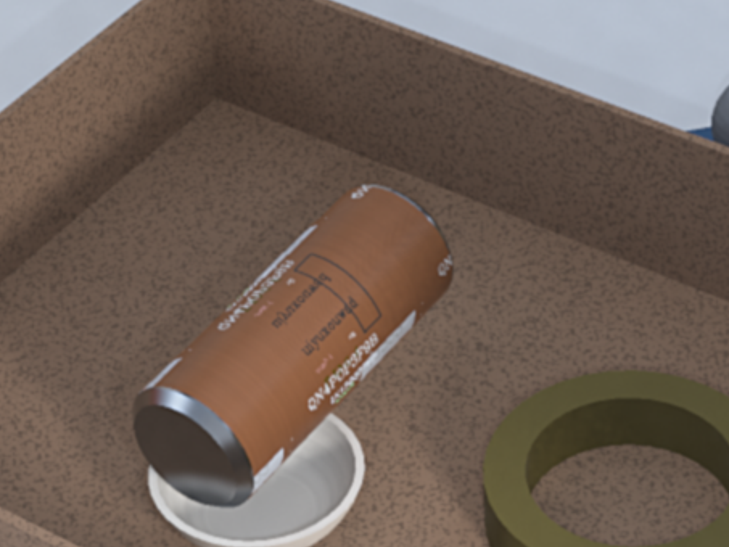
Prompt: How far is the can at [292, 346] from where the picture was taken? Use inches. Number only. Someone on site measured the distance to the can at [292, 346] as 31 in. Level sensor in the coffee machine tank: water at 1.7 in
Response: 31

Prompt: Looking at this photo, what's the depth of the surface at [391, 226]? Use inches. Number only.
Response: 32.3

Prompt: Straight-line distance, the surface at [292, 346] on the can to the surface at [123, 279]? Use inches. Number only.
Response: 5.1

